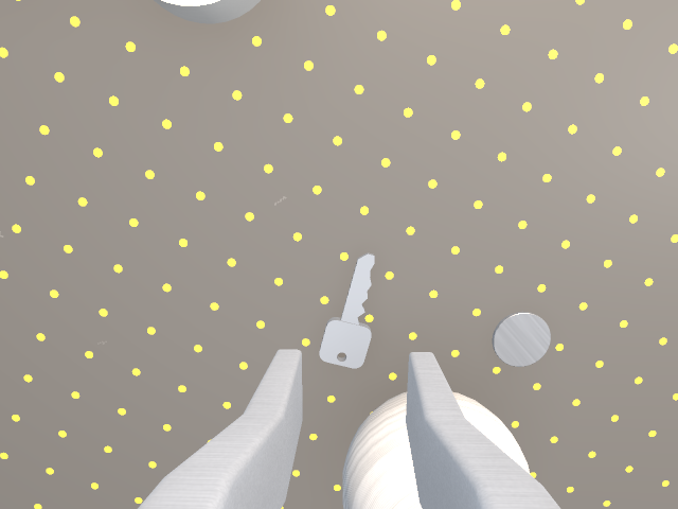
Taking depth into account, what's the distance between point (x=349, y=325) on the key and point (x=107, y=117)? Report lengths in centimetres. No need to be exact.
Point (x=349, y=325) on the key and point (x=107, y=117) are 12 cm apart.
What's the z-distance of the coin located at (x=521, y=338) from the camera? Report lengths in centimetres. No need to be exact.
The depth of the coin located at (x=521, y=338) is 18 cm.
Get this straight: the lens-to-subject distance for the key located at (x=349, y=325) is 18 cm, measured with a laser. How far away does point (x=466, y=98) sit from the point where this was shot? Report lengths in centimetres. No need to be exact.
The camera sees point (x=466, y=98) at a depth of 16 cm.
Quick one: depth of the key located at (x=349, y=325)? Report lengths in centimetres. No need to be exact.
The distance between the lens and the key located at (x=349, y=325) is 18 cm.
